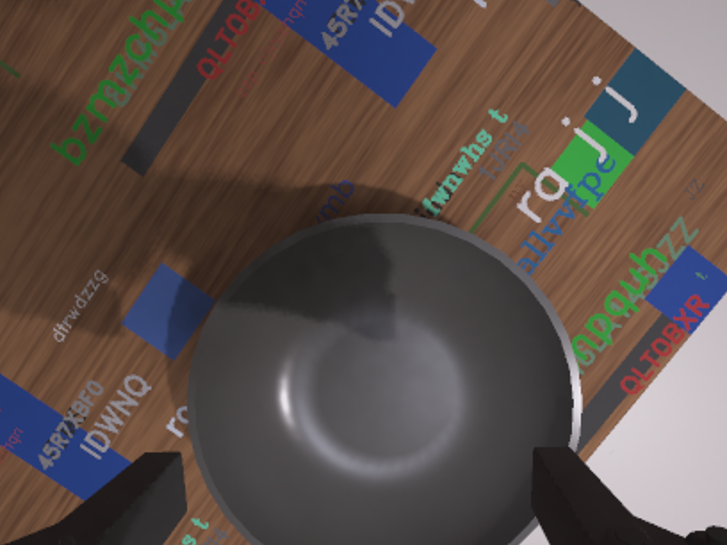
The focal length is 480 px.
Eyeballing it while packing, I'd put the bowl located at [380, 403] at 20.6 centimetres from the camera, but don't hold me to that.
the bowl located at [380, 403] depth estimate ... 20.1 centimetres.
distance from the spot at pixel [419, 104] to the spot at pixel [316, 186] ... 5.3 centimetres.
